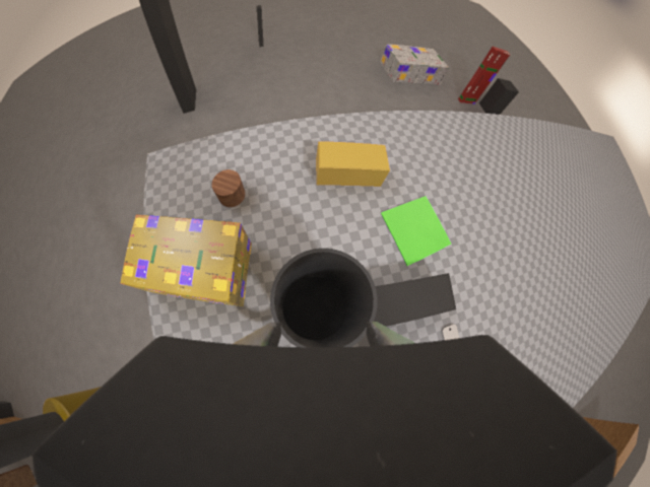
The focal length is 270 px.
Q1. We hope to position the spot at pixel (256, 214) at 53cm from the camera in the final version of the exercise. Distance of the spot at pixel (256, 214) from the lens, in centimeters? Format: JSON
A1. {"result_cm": 32}

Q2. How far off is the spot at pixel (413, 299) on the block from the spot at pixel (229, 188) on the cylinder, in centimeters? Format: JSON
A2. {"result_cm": 24.2}

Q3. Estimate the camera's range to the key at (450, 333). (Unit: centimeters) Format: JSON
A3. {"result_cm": 29.6}

